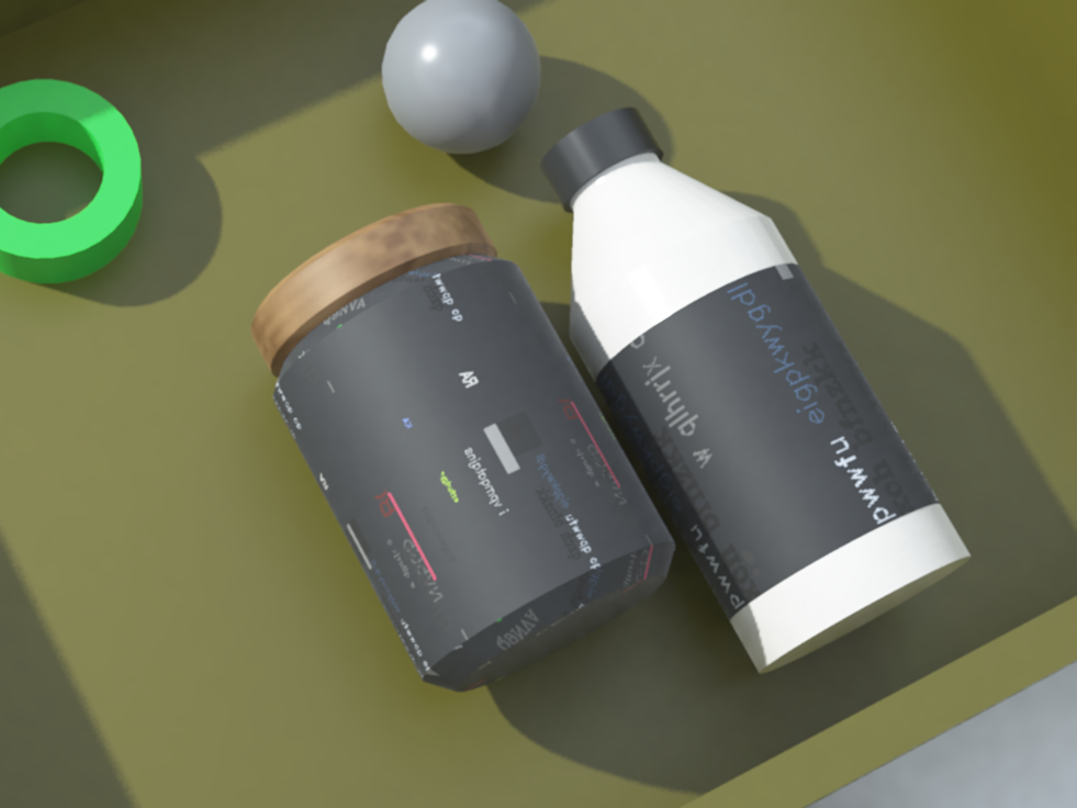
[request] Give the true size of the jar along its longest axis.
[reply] 116 millimetres.
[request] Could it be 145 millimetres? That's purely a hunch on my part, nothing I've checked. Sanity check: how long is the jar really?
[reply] 116 millimetres.
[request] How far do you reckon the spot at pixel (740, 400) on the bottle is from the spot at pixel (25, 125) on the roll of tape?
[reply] 206 millimetres.
